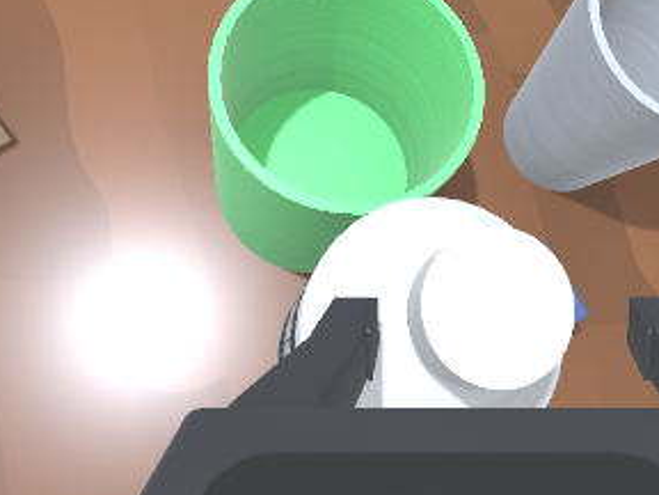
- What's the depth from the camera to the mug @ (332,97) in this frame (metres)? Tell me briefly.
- I'd say 0.311 m.
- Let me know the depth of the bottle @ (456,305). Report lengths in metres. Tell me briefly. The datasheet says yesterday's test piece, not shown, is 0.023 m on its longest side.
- About 0.144 m.
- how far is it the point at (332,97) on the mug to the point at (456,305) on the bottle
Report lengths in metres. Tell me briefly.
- roughly 0.183 m
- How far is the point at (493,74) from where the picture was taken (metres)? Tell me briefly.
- Somewhere near 0.325 m.
